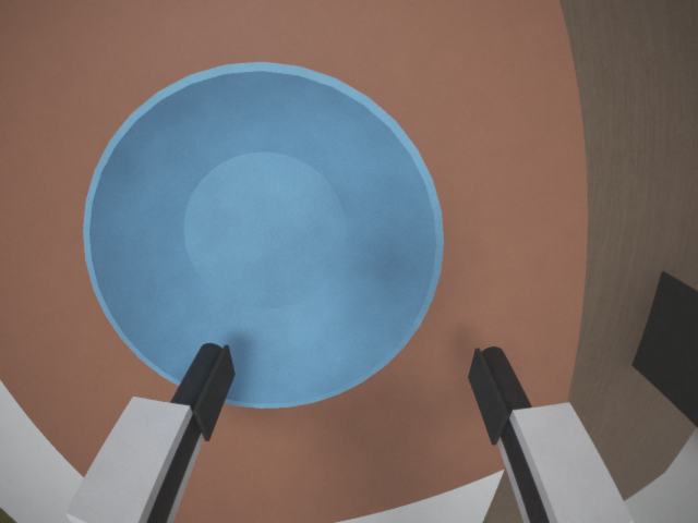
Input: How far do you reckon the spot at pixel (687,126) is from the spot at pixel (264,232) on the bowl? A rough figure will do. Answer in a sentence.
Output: Taking depth into account, the spot at pixel (264,232) on the bowl and the spot at pixel (687,126) are 80 inches apart.
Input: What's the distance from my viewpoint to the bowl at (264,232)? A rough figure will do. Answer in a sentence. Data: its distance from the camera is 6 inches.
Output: The bowl at (264,232) has a depth from the camera of 6 inches.
